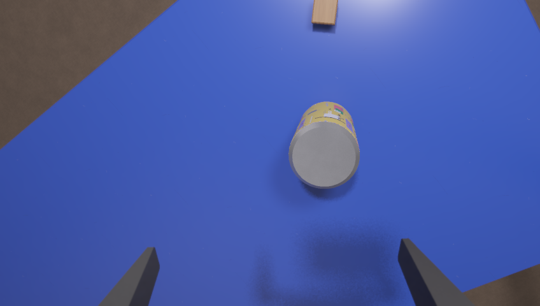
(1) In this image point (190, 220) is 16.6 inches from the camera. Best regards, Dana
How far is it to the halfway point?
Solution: 8.3 inches
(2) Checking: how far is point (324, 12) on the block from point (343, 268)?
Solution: 10.9 inches
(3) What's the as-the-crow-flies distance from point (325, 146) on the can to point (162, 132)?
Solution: 8.2 inches
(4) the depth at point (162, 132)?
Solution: 15.5 inches
